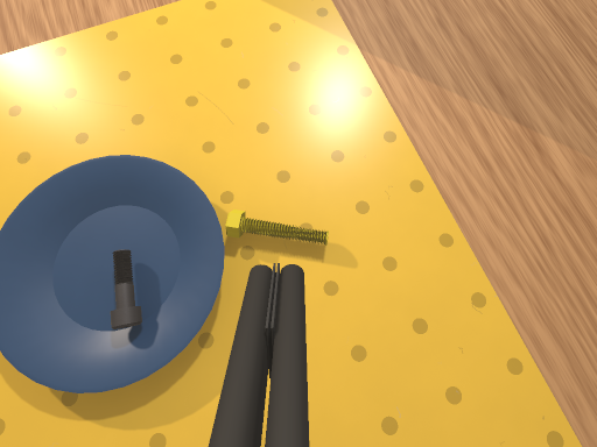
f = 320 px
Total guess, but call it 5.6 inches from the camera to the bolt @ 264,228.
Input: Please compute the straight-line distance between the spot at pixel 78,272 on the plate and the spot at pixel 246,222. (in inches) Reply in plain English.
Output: In the real scene, the spot at pixel 78,272 on the plate and the spot at pixel 246,222 are separated by 5.1 inches, point to point.
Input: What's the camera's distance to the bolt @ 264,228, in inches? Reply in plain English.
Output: Relative to the camera, the bolt @ 264,228 sits at a depth of 9.2 inches.
